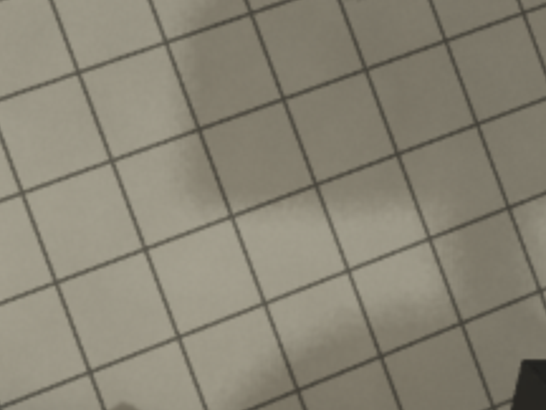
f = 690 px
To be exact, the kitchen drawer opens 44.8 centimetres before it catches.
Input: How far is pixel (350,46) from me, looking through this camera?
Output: 13.6 centimetres
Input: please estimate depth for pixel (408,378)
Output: 13.1 centimetres
